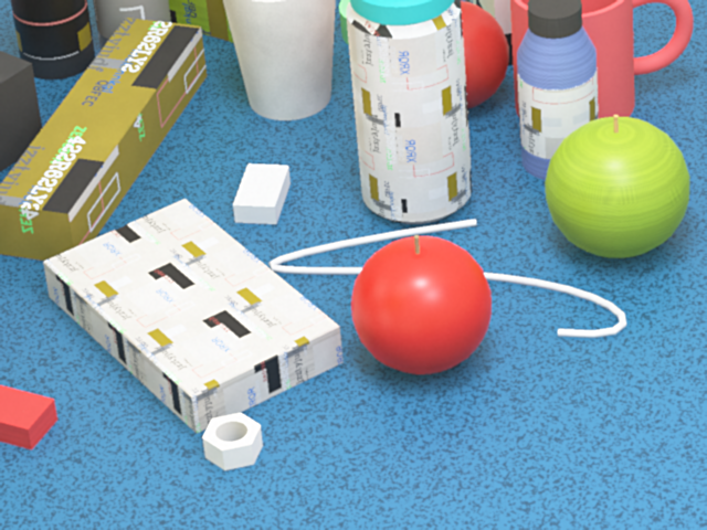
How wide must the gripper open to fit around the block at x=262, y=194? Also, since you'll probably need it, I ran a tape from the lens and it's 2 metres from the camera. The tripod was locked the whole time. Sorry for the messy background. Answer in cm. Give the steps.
Depth ≈ 200.0 cm (from the question)
Opposite edges: (237, 192), (285, 195)
Span in the image = √((285 − 237)² + (195 − 192)²) = 48 px
Focal length ≈ 2890 px
Real span = depth × span in the image ÷ focal length = 200.0 × 48 ÷ 2890 = 3.3 cm
